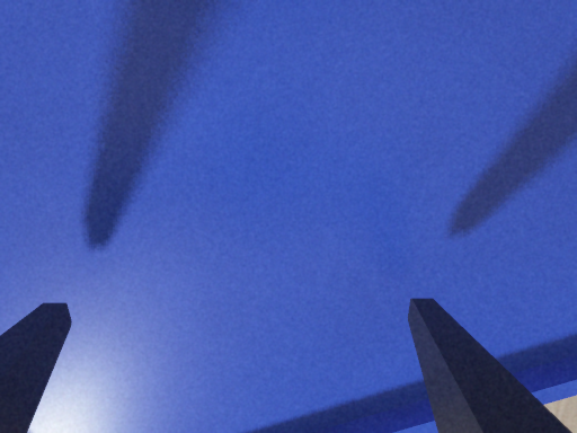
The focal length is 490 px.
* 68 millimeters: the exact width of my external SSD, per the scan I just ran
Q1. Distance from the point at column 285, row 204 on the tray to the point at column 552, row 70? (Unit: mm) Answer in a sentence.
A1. My estimate is 69 millimeters.

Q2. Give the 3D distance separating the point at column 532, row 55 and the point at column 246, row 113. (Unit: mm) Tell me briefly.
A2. Around 66 millimeters.

